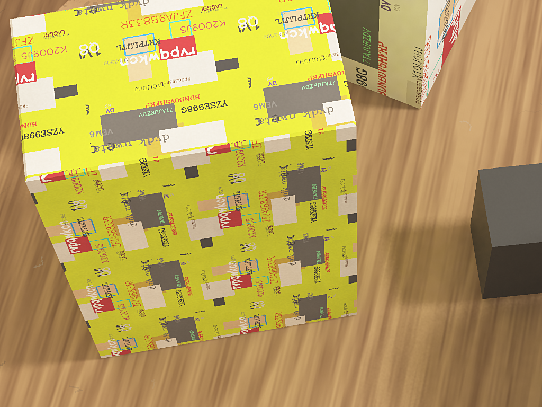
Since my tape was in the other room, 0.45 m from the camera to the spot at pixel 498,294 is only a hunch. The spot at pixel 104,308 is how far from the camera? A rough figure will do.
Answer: around 0.53 m
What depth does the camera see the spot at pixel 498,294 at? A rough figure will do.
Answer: around 0.57 m
